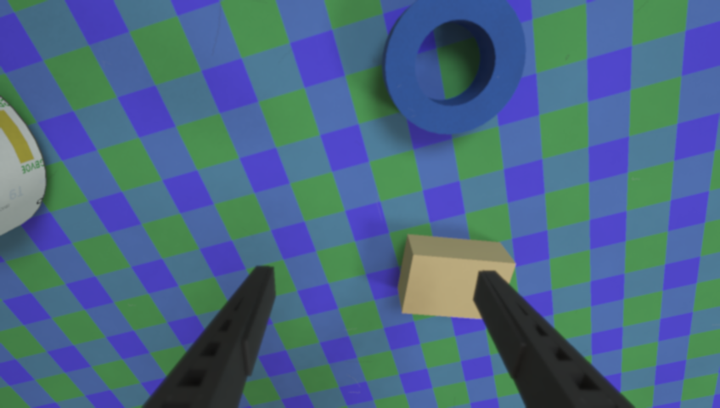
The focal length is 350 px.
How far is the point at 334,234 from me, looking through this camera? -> ~0.192 m
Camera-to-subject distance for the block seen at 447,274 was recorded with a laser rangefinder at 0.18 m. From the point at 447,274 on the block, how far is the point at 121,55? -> ~0.183 m
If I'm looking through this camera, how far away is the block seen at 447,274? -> 0.18 m
